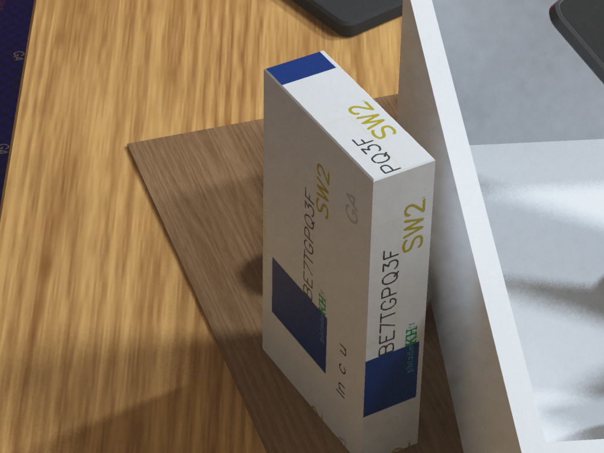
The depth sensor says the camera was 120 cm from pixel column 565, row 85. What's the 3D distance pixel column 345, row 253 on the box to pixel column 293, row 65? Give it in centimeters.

8.6

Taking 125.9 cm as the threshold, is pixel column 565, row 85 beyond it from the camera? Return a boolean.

False

